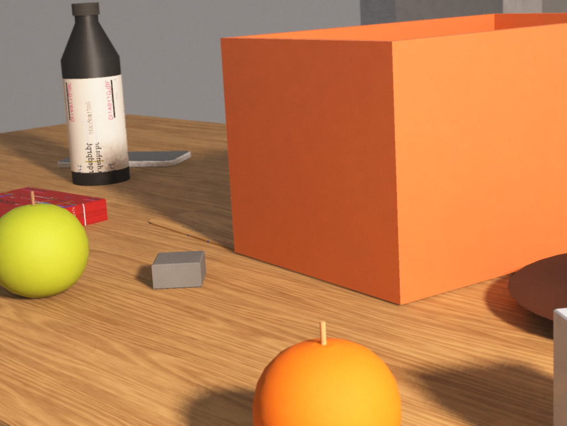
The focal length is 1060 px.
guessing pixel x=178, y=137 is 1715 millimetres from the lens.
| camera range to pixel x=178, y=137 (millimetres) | 1528 |
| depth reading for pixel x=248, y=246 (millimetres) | 831 |
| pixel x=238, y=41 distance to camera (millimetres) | 794 |
